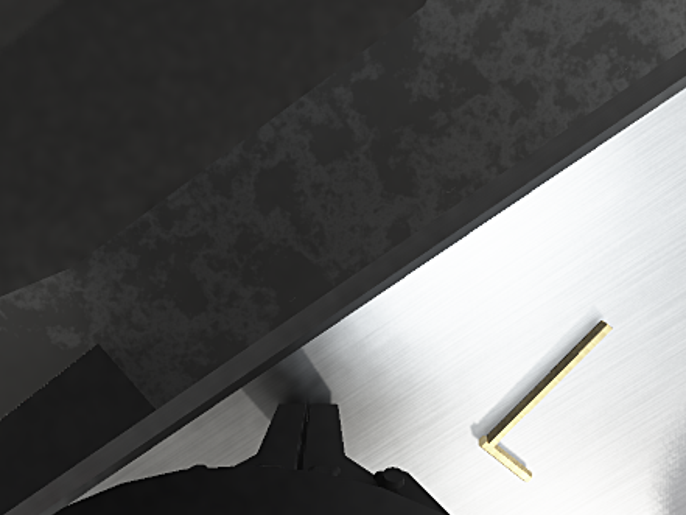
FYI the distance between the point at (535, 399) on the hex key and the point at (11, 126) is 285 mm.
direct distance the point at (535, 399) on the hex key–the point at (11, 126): 285 mm
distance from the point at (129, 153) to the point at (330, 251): 446 mm
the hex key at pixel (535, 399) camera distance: 120 mm
